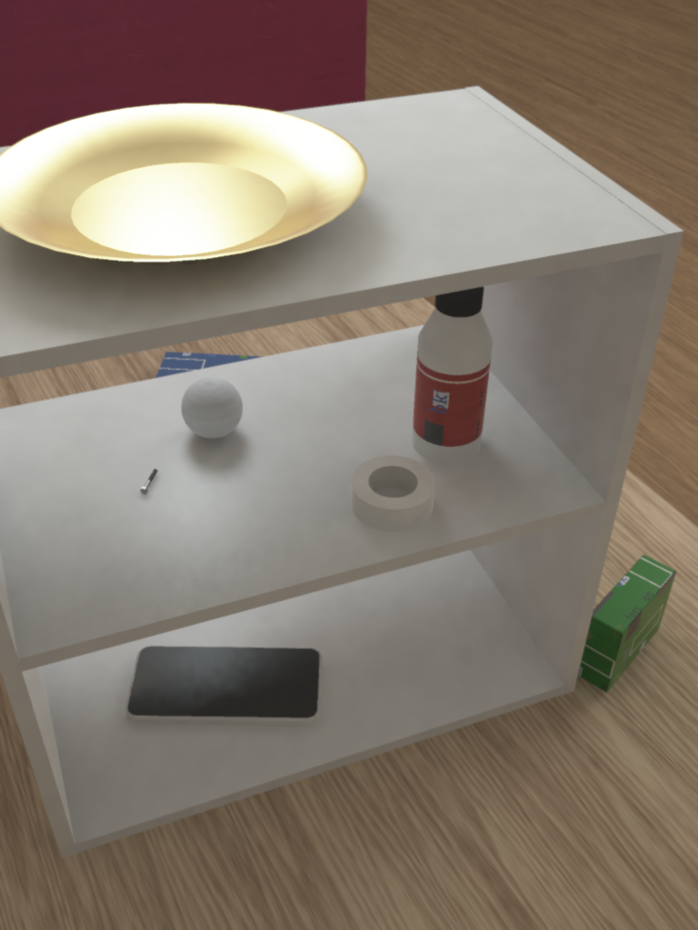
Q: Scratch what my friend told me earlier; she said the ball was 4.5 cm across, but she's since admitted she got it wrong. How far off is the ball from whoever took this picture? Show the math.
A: Real size ≈ 4.2 cm
Edge pixels: (181, 407), (242, 407)
Apparent size = 242 − 181 = 61 px
Focal length ≈ 1000 px
Distance from the camera = focal length × real size ÷ apparent size = 1000 × 4.2 ÷ 61 = 68.9 cm
